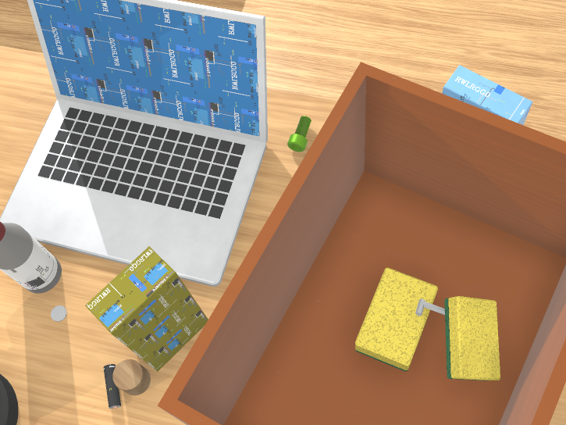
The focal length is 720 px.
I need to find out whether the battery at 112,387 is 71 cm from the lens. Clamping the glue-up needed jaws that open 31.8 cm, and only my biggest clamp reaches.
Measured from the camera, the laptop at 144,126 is 99.5 cm away.
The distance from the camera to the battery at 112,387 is 85 cm.
